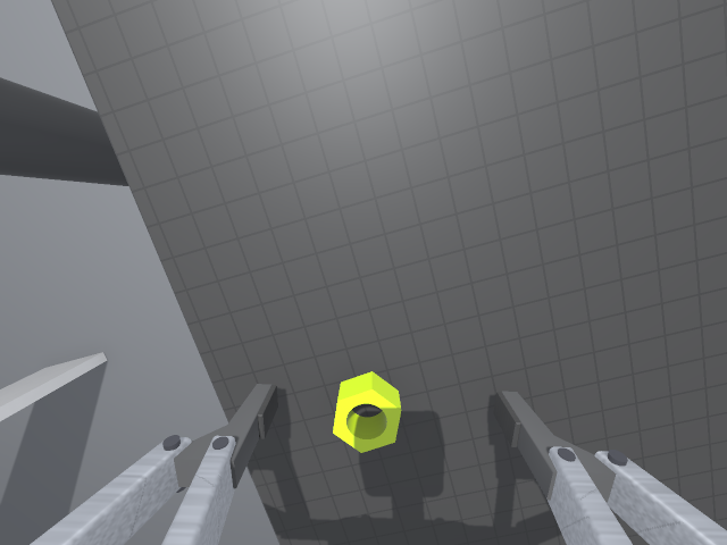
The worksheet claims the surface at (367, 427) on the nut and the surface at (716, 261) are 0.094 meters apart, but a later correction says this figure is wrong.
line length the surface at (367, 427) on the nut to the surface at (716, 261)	0.153 meters
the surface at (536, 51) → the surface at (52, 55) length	1.431 meters
